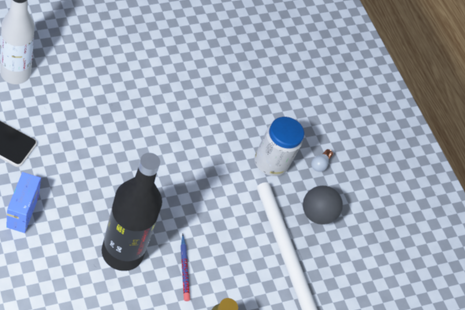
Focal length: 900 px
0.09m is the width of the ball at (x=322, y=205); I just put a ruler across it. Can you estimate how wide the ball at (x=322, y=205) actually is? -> 0.09m.
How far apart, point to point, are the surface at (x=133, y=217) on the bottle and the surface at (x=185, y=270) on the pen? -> 0.28m.
